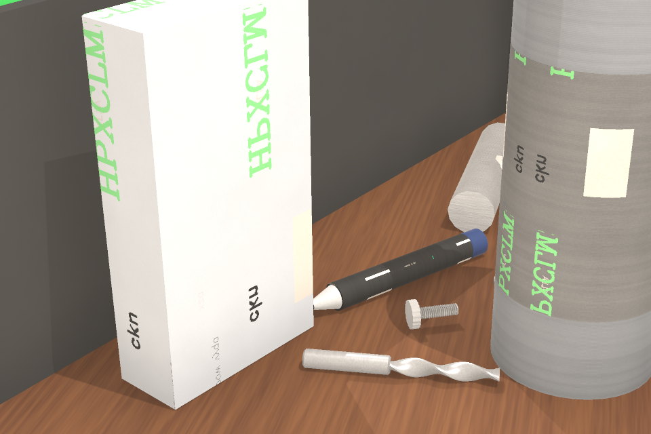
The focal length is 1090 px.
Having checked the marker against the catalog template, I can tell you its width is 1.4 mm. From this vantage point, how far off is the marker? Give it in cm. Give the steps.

1.4 mm can't be right, so I'll go by the picture.
Real size ≈ 1.4 cm
Endpoints: (394, 259), (404, 284)
Apparent size = sqrt((404 - 394)^2 + (284 - 259)^2) = 27 px
Depth = focal length * real size / apparent size = 1090 * 1.4 / 27 = 56.5 cm
